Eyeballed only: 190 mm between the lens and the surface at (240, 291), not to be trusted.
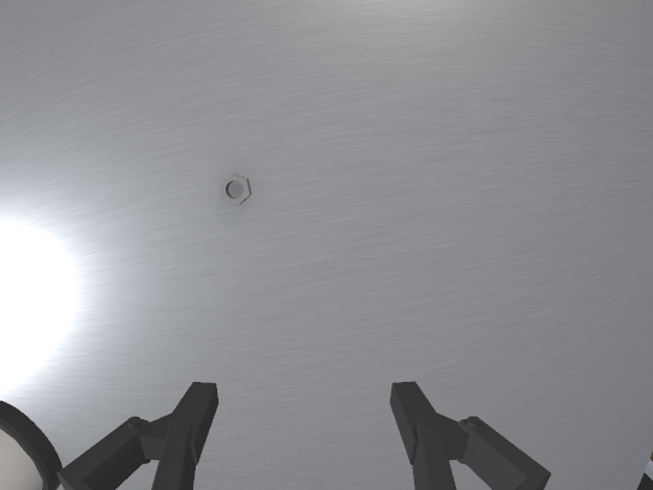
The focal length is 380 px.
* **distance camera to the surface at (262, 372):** 190 mm
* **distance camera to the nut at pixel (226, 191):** 168 mm
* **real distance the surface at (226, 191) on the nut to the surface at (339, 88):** 71 mm
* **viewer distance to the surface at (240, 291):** 182 mm
